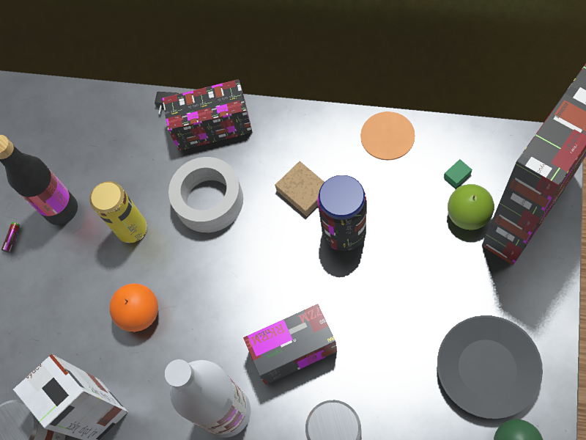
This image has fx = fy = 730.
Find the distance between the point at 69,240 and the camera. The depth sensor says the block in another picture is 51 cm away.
122 cm.

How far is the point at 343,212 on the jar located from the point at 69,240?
48 cm.

